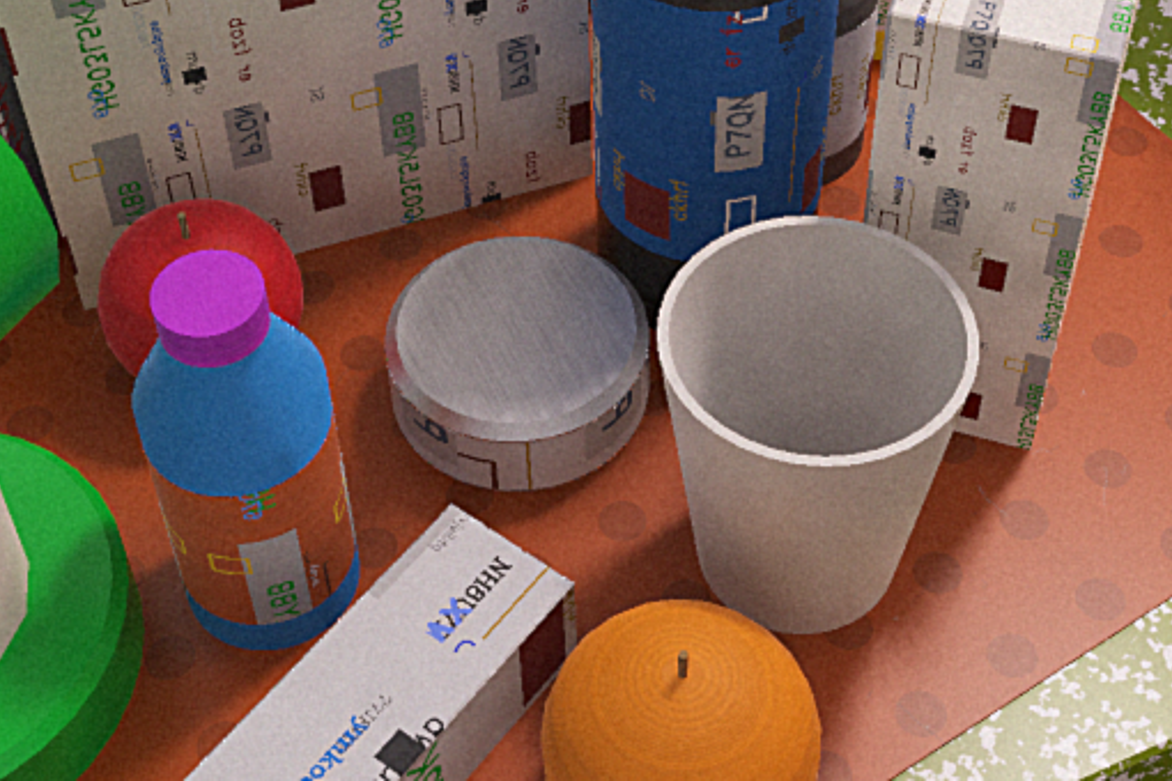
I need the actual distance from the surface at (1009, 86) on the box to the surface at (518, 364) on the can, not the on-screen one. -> In the real scene, the surface at (1009, 86) on the box and the surface at (518, 364) on the can are separated by 7.3 inches, point to point.
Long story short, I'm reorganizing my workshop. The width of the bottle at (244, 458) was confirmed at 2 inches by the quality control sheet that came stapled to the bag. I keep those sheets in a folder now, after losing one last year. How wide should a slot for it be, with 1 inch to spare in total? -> That would be 3 inches.
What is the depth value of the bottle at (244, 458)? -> The scene depth at the bottle at (244, 458) is 22.3 inches.
